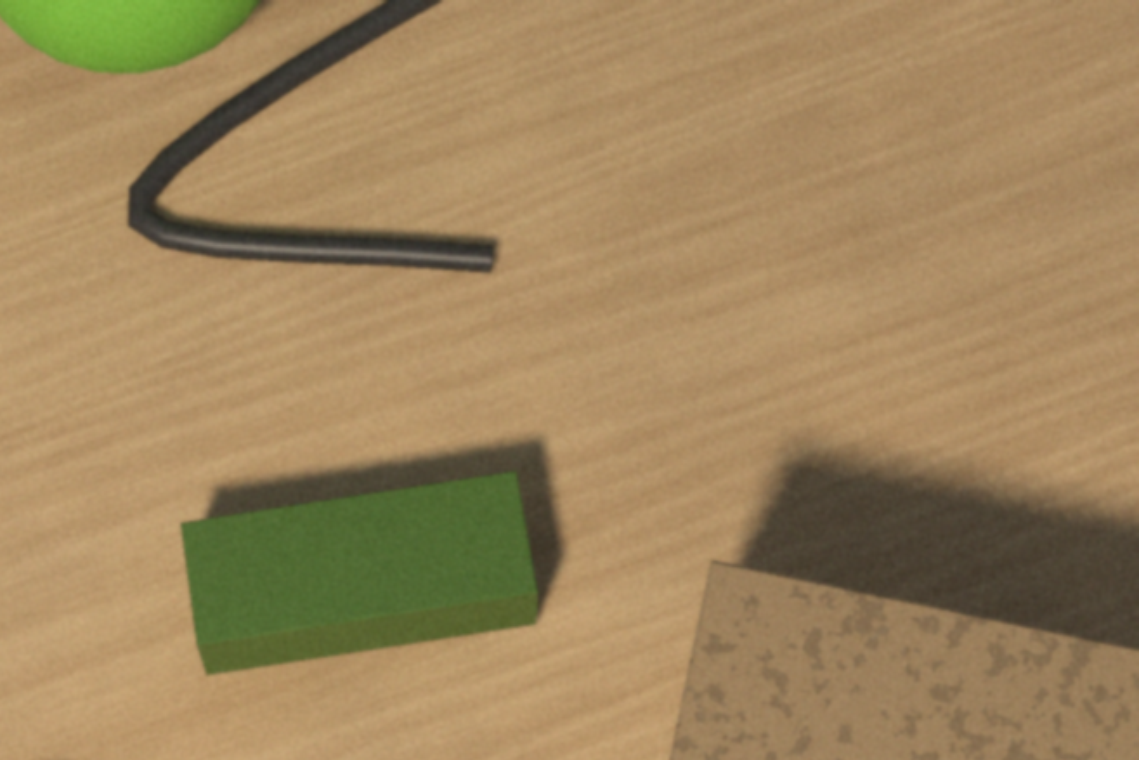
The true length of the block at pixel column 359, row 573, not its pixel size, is 7 centimeters.
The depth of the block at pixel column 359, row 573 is 58 centimeters.
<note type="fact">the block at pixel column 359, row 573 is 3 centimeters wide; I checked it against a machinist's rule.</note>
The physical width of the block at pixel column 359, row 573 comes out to 3 centimeters.
